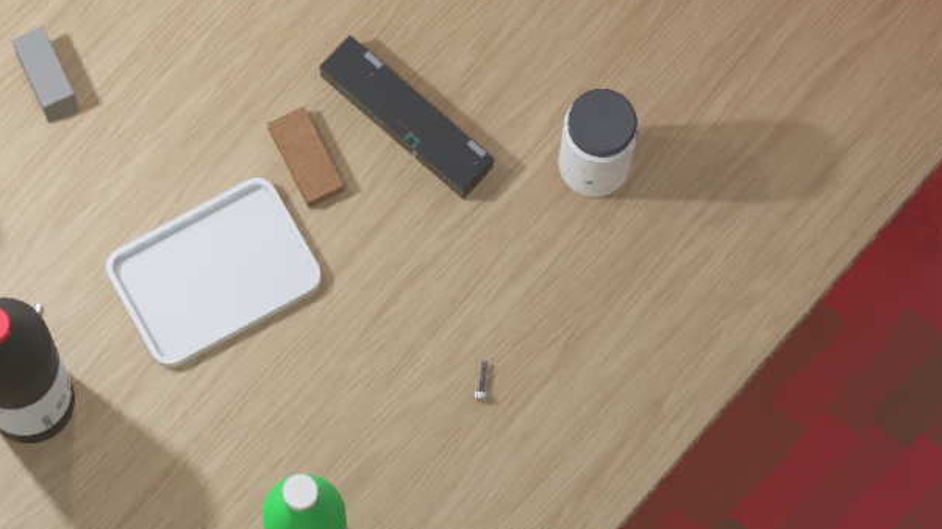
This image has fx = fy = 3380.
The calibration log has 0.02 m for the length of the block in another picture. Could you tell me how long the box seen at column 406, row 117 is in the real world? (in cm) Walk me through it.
Distance from the camera ≈ 332.5 cm
Opposite edges: (332, 53), (480, 180)
Size in the image = √((480 - 332)² + (180 - 53)²) = 195 px
True size = distance from the camera × size in the image / focal length = 332.5 × 195 / 3380 = 19.2 cm
